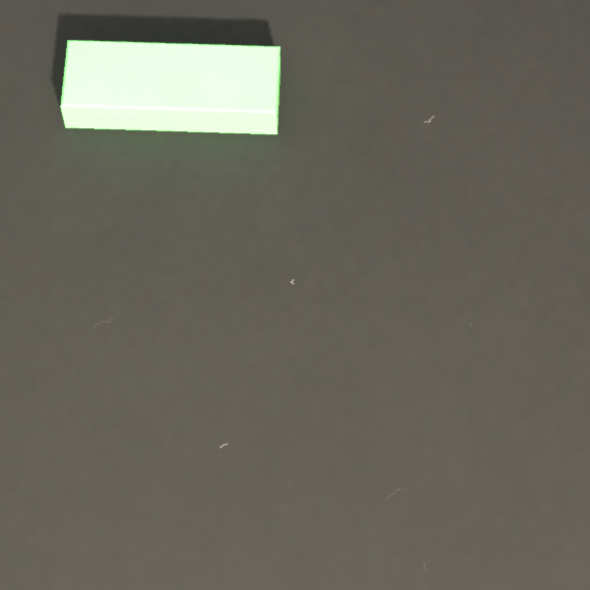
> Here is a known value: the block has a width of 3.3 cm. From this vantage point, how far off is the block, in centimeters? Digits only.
74.1
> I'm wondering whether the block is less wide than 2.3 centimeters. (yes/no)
no
